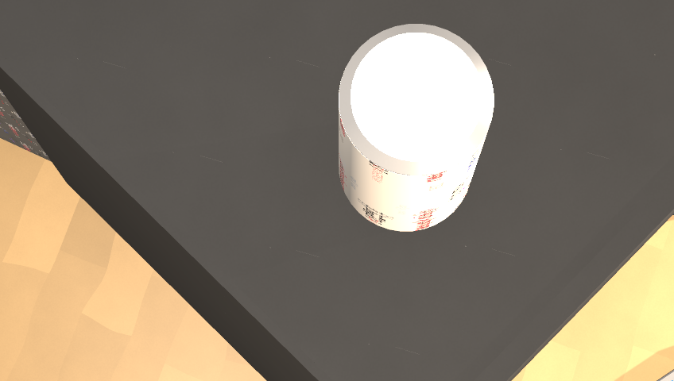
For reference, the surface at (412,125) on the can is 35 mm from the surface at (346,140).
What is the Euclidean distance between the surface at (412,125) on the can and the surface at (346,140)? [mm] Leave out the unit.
35
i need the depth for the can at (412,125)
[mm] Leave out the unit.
896
